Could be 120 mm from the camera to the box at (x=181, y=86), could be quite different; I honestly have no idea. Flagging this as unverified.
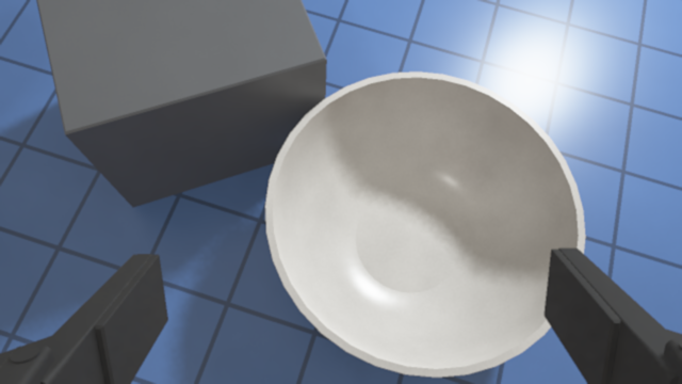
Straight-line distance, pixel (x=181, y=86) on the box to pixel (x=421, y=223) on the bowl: 137 mm.
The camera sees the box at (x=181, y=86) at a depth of 212 mm.
